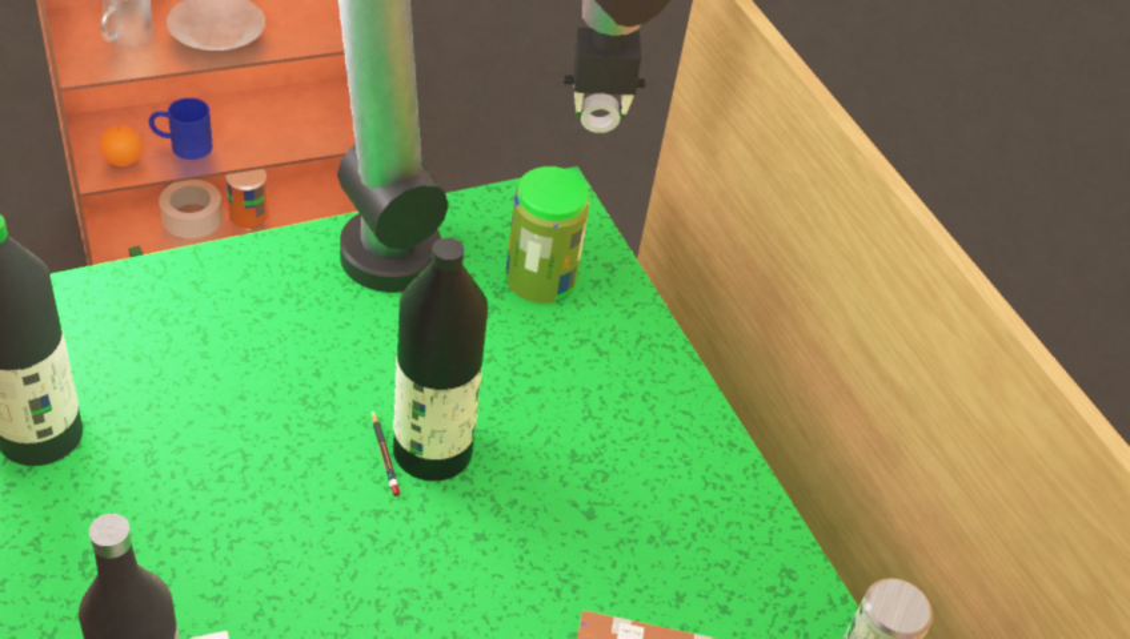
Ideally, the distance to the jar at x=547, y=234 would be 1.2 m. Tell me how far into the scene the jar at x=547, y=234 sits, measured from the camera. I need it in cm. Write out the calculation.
Actual size ≈ 8.6 cm
Edge pixels: (510, 229), (582, 241)
Size in the image = √((582 - 510)² + (241 - 229)²) = 73 px
Focal length ≈ 1400 px
Depth = focal length × actual size / size in the image = 1400 × 8.6 / 73 = 164.9 cm
